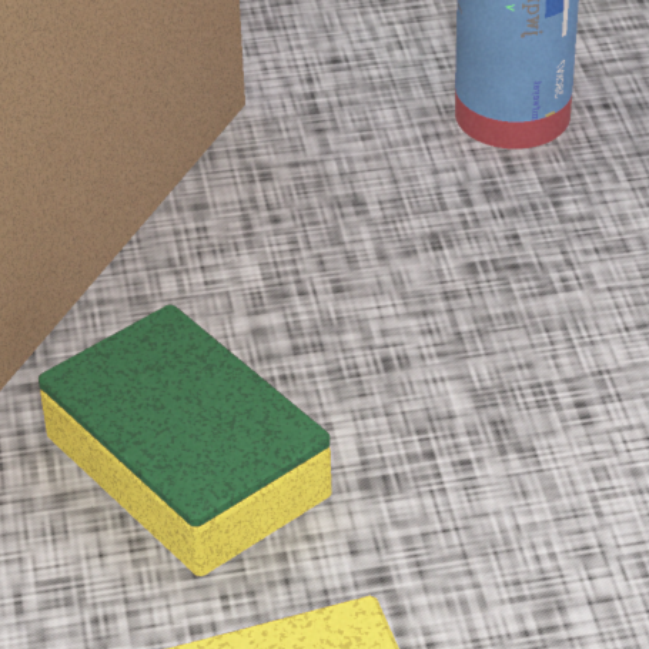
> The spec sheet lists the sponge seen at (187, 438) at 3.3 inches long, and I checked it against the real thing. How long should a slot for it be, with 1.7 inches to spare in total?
5 inches
